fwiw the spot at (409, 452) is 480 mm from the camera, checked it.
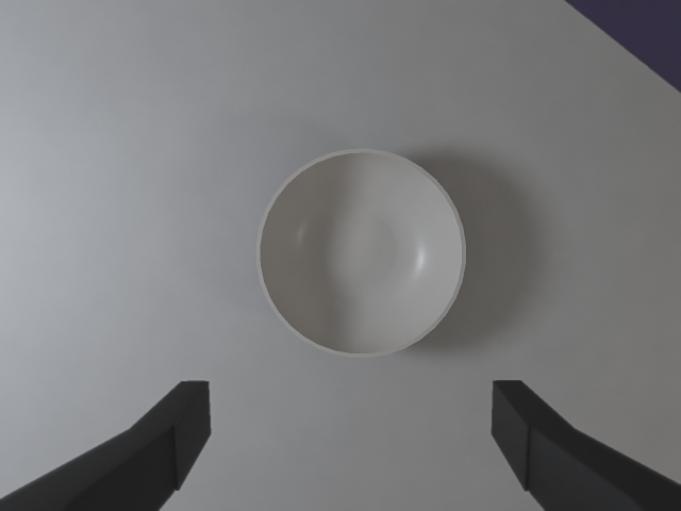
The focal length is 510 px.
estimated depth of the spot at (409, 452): 480 mm
